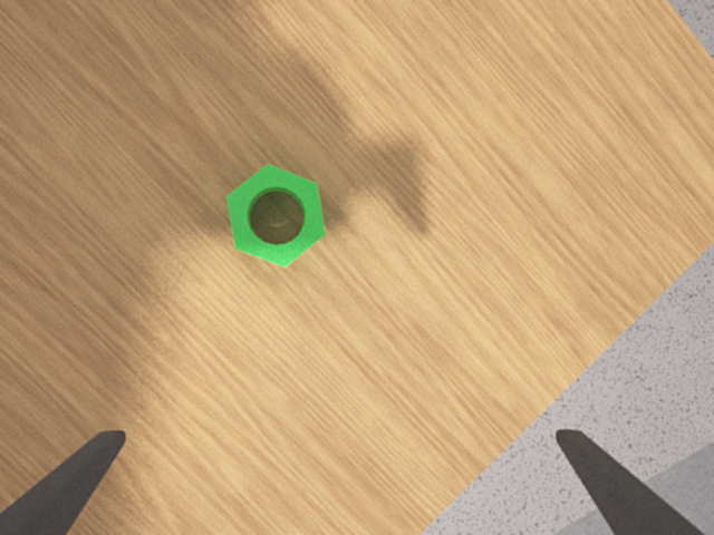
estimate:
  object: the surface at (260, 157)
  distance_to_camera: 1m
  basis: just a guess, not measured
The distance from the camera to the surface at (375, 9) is 0.256m.
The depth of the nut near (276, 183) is 0.234m.
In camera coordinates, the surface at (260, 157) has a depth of 0.253m.
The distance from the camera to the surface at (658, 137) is 0.279m.
